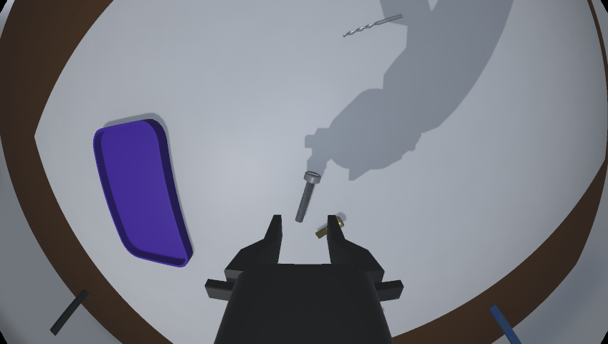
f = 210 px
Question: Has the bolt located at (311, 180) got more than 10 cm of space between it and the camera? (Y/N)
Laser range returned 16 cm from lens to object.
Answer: Y.

